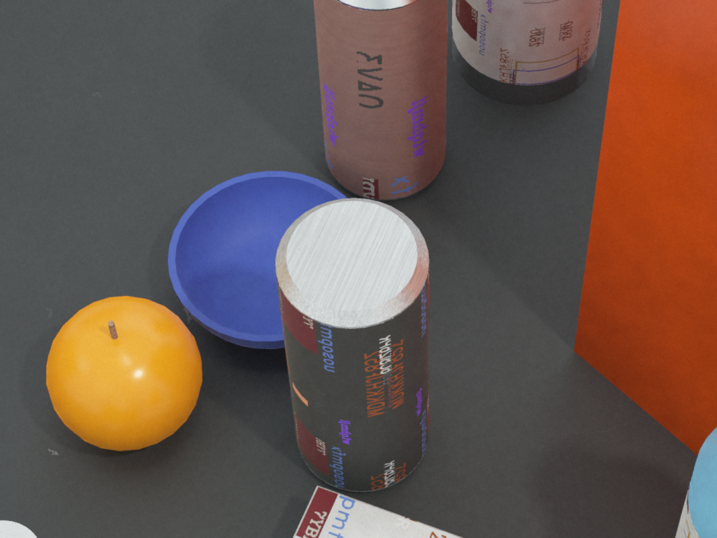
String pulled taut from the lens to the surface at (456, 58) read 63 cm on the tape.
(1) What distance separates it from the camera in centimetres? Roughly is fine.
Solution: That's 63 cm.
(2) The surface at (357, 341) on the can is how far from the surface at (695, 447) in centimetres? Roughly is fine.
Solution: I get 13 cm.
